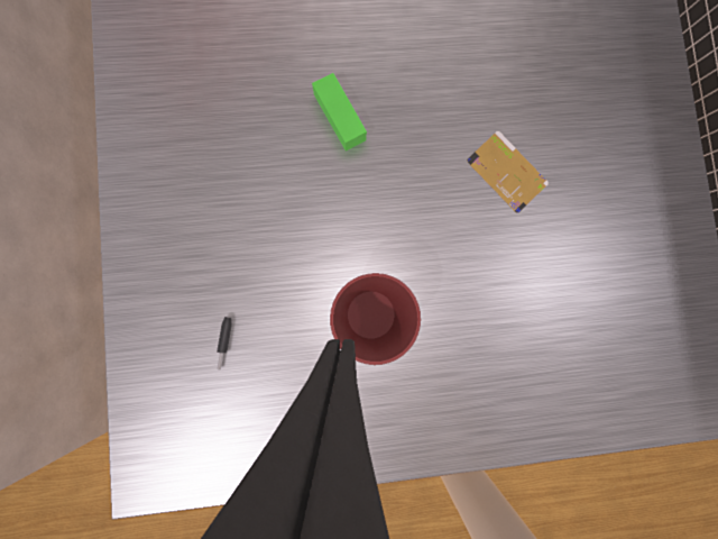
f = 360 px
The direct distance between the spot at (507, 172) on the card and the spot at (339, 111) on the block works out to 20.3 cm.
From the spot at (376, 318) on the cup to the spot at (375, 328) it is 1.1 cm.
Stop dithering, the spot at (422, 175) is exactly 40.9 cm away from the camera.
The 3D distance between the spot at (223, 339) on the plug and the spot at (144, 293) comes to 10.1 cm.
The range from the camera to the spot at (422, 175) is 40.9 cm.
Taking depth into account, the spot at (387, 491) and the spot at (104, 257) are 92 cm apart.
